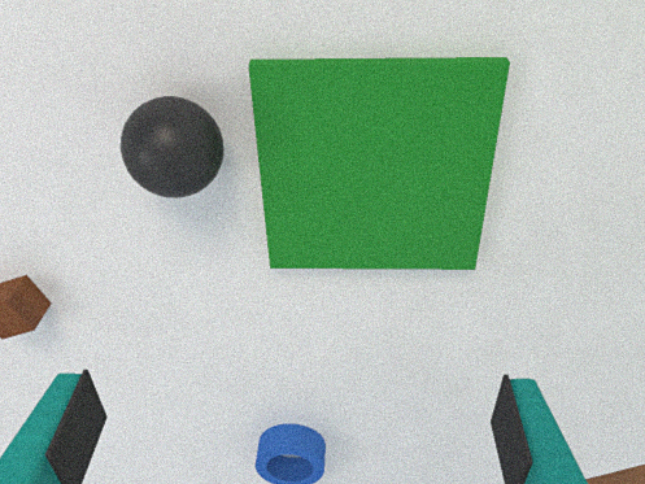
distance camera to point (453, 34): 238 mm
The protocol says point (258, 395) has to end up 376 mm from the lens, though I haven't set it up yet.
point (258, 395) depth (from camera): 375 mm
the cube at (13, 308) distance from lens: 308 mm
